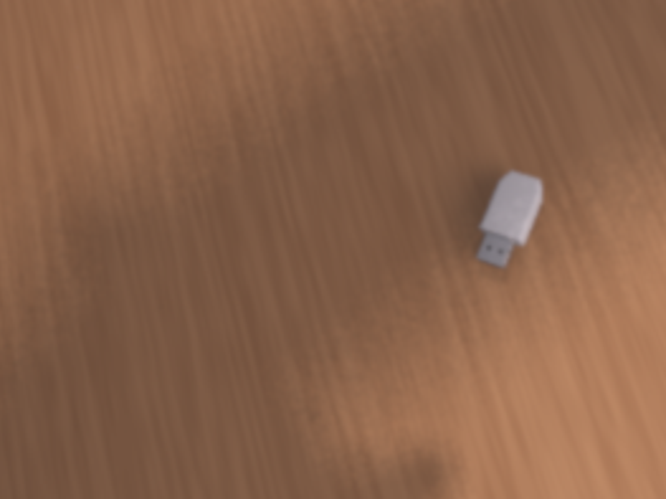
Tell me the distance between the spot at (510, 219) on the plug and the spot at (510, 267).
2 cm

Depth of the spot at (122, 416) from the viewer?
35.4 cm

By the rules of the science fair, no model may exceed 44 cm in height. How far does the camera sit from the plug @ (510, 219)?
30.5 cm

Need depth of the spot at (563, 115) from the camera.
31.9 cm

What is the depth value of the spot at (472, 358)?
30.2 cm

